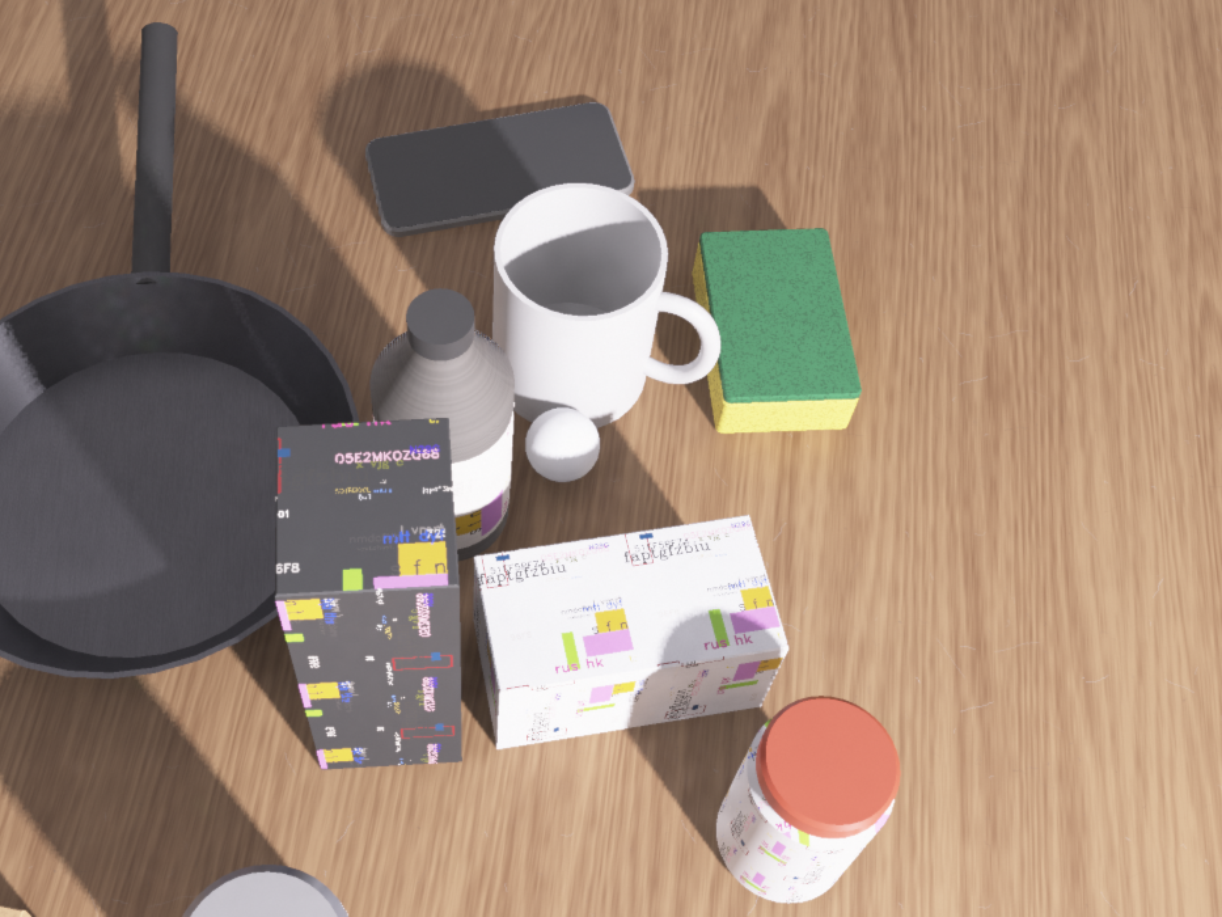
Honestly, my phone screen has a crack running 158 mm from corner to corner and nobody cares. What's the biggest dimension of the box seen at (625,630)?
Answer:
138 mm
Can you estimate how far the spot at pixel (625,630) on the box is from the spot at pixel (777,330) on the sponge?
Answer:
220 mm
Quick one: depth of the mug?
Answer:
840 mm
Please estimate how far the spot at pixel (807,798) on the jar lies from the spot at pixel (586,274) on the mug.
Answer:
343 mm
